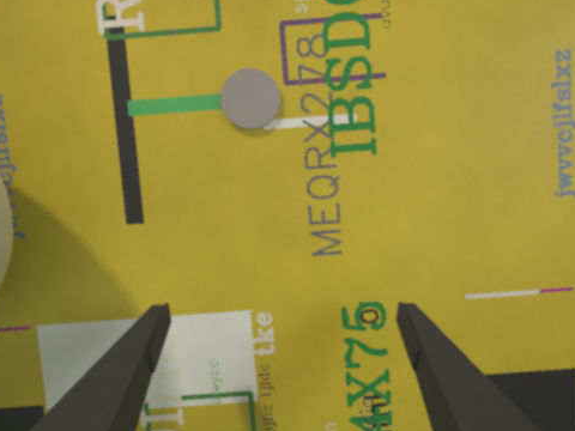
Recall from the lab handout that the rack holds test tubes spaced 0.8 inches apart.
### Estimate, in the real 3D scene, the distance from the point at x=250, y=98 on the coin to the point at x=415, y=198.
approximately 2.9 inches

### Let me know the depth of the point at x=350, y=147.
approximately 6.5 inches

